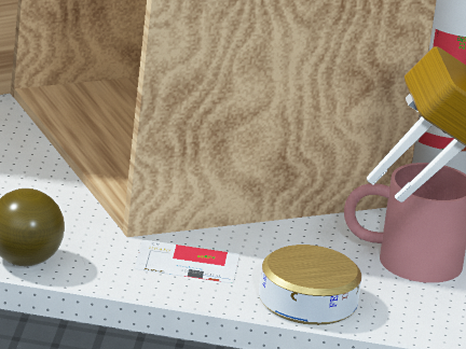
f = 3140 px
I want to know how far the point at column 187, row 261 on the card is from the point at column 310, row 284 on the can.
approx. 0.14 m
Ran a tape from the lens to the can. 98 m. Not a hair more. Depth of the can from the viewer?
I think there's been a mix-up: it looks like 2.63 m, not 98 m.
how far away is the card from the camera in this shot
approx. 2.72 m
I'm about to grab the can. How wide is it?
approx. 0.08 m
